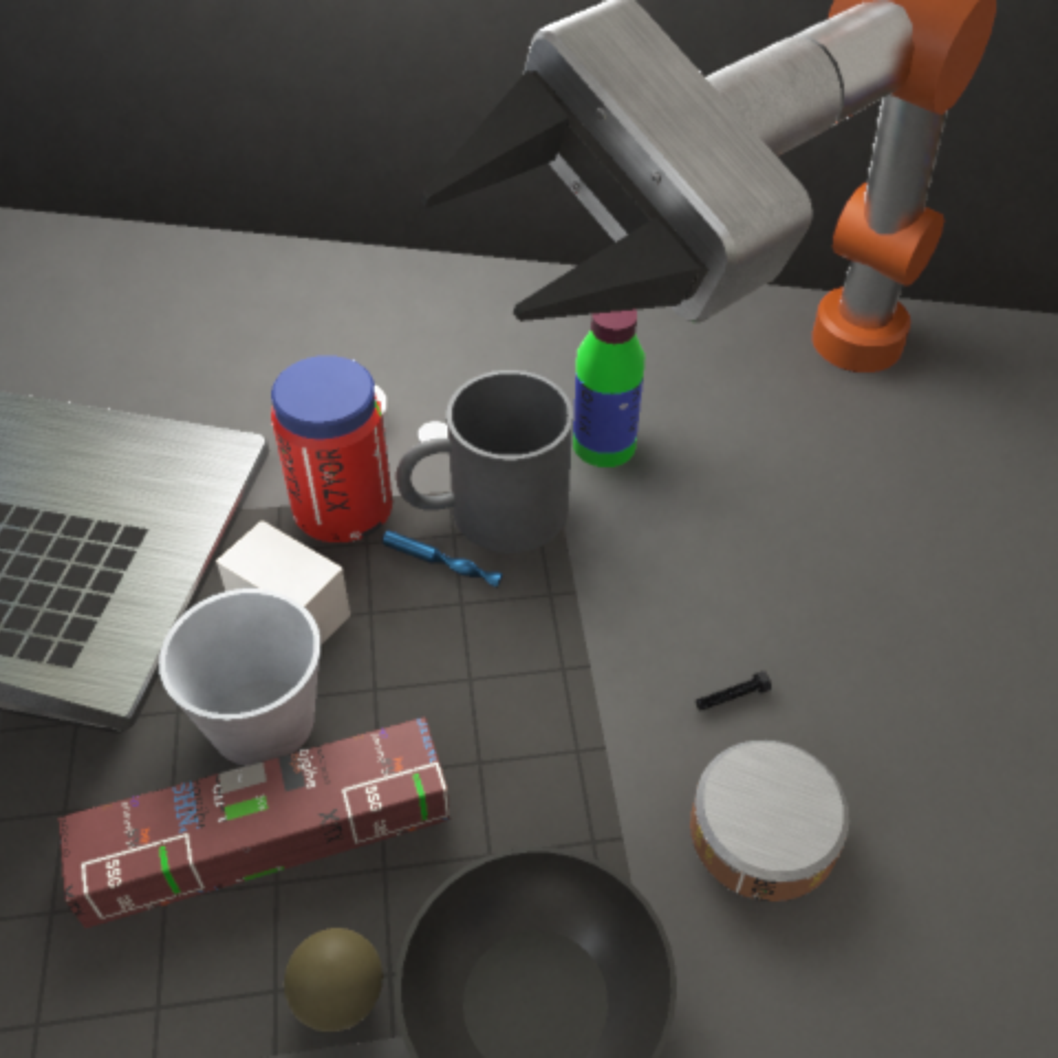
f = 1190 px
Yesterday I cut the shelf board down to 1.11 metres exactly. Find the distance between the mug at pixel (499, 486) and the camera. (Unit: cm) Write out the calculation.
Real size ≈ 9.1 cm
Endpoints: (448, 423), (567, 495)
Size in pixels = √((567 - 448)² + (495 - 423)²) = 139 px
Depth = focal length · real size / size in pixels = 1190 · 9.1 / 139 = 77.9 cm
